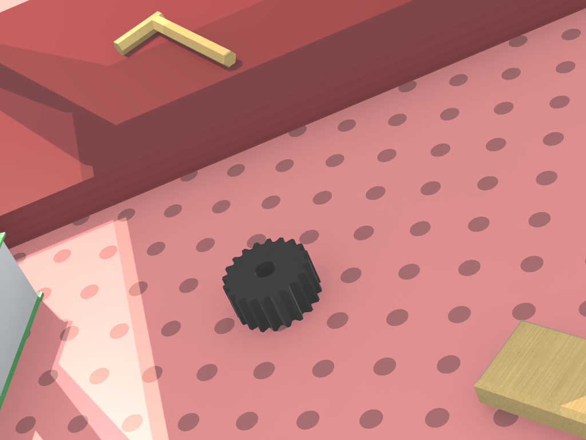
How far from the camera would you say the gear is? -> 48 cm
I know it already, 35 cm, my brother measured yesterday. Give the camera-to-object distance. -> 35 cm
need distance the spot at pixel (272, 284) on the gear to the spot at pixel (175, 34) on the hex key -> 13 cm
